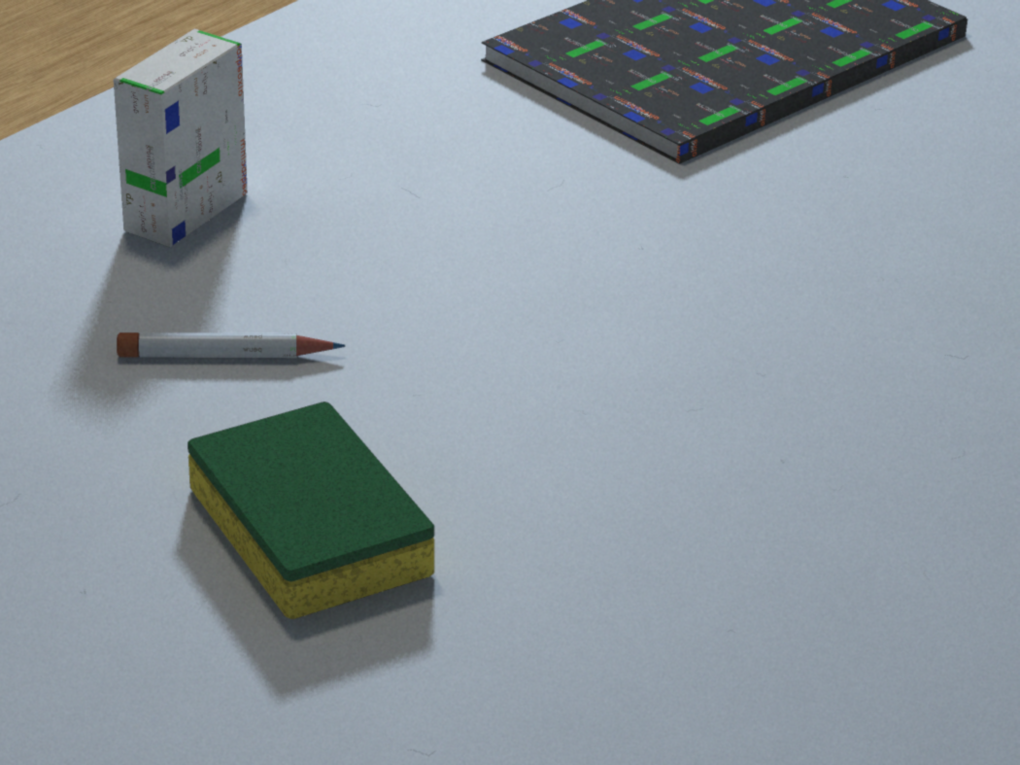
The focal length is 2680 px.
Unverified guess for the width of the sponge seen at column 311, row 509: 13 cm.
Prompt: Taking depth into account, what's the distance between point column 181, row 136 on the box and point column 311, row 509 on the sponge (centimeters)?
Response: 27.8

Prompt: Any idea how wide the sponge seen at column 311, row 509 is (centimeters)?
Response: 7.4

